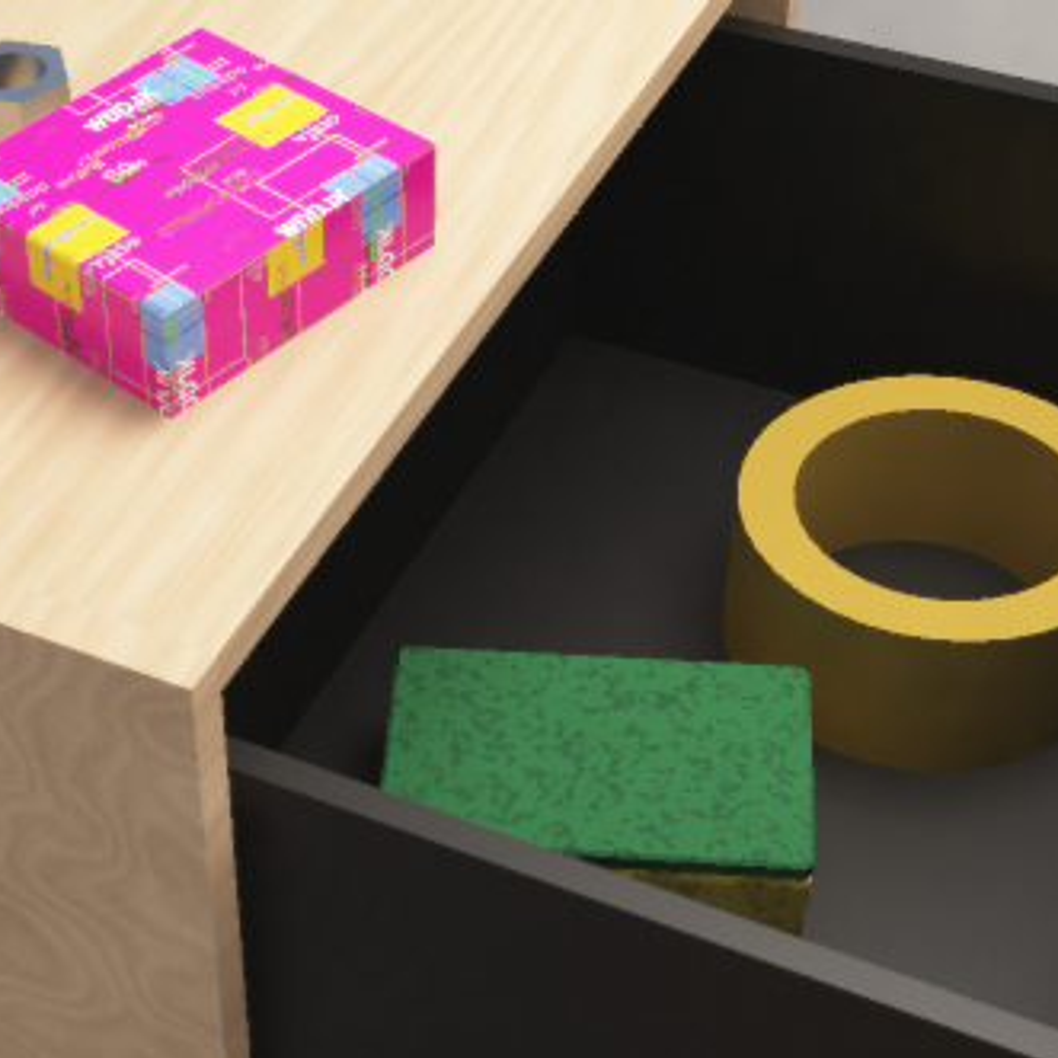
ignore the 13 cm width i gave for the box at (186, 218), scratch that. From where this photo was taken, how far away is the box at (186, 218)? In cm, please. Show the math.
Actual span ≈ 8.9 cm
Edge pixels: (19, 321), (350, 103)
Apparent span = sqrt((350 - 19)^2 + (321 - 103)^2) = 396 px
Focal length ≈ 2560 px
Distance from the camera = focal length * actual span / apparent span = 2560 * 8.9 / 396 = 57.5 cm
